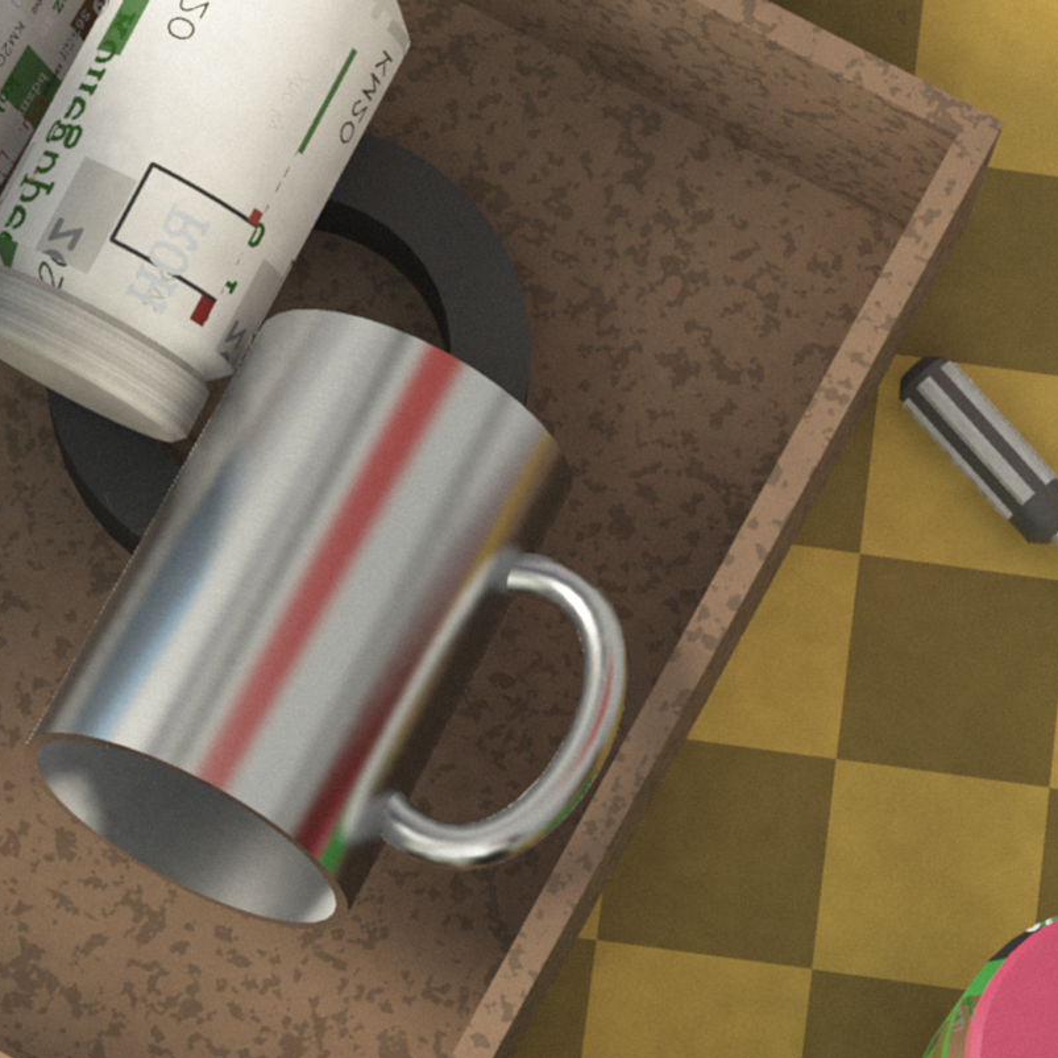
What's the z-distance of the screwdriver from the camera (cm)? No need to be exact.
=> 115 centimetres.
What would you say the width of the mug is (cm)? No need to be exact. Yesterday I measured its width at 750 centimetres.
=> It looks closer to 11 centimetres, so I'd double-check that 750 centimetres.
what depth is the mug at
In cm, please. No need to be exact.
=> 104 centimetres.
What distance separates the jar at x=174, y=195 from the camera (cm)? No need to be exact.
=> 108 centimetres.
